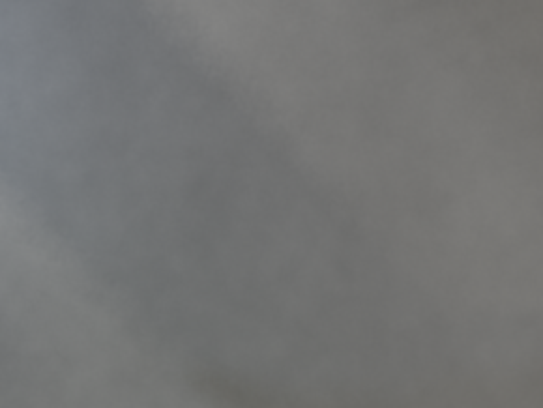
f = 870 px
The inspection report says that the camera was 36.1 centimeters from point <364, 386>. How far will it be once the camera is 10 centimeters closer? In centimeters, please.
26.1 centimeters
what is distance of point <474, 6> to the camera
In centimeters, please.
34.7 centimeters
